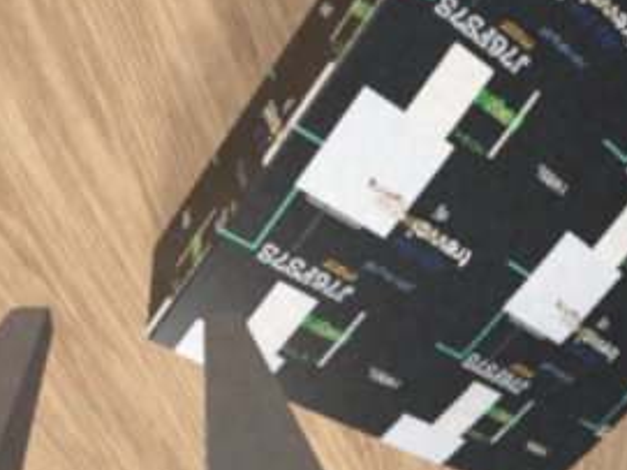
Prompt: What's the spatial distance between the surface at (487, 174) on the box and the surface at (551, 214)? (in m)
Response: 0.02 meters

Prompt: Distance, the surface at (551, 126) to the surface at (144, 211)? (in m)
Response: 0.104 meters

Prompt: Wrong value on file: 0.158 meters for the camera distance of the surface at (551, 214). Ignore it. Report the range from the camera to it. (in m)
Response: 0.146 meters

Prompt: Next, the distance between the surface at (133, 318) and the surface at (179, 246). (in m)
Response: 0.045 meters

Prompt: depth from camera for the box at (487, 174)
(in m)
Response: 0.139 meters

